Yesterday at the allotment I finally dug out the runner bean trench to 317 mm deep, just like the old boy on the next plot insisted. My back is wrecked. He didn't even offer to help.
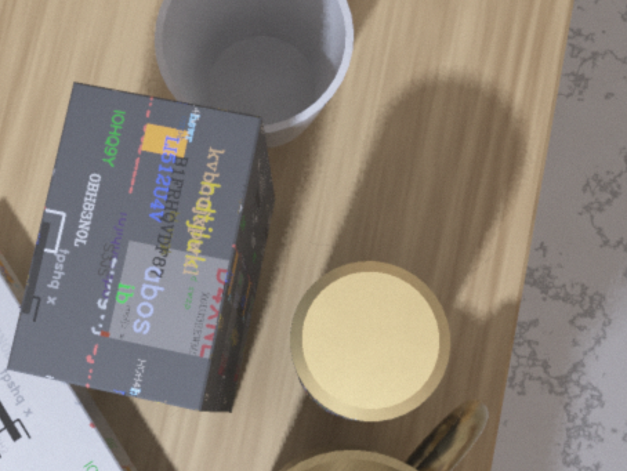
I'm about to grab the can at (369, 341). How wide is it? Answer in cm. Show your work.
Depth ~ 41.9 cm
Opposite edges: (290, 341), (449, 341)
Apparent size = 449 - 290 = 159 px
Focal length ~ 1270 px
True size = depth * apparent size / focal length = 41.9 * 159 / 1270 = 5.2 cm
